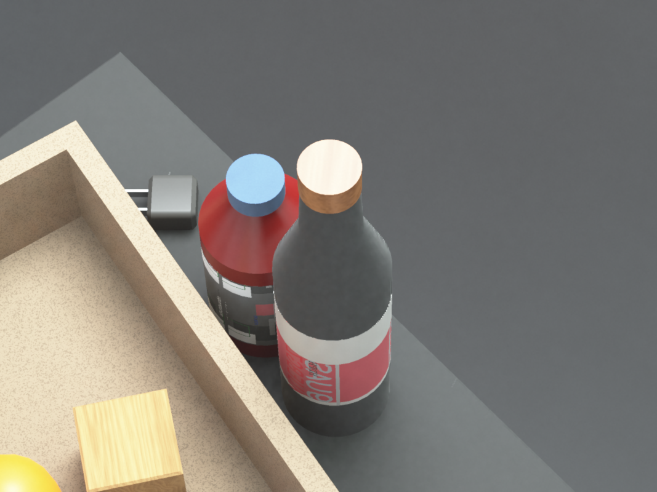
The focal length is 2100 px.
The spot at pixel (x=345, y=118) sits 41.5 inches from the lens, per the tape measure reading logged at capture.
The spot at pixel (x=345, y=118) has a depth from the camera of 41.5 inches.
